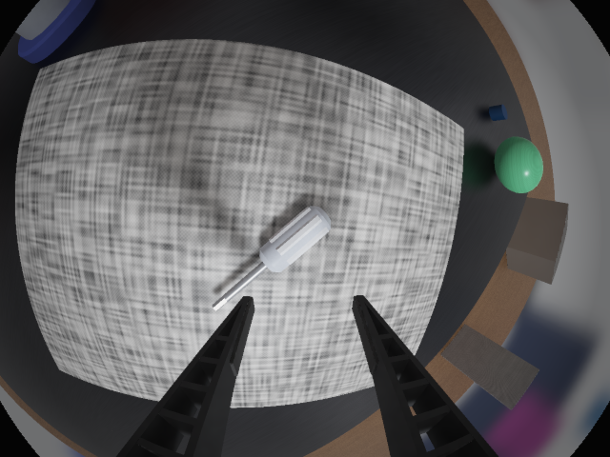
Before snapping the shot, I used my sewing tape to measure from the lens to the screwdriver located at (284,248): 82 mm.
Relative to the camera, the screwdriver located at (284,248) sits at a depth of 82 mm.
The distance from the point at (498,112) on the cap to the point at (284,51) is 188 mm.
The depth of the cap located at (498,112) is 120 mm.
